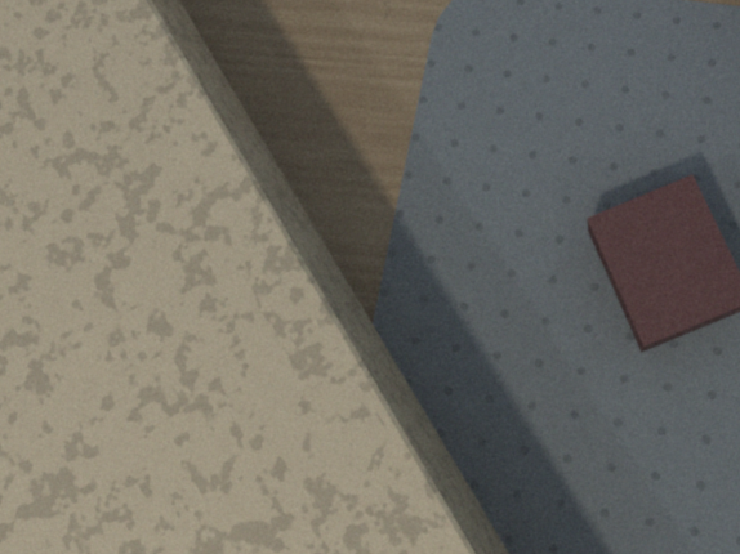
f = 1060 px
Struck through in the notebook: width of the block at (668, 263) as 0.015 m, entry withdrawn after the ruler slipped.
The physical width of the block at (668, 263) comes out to 0.024 m.
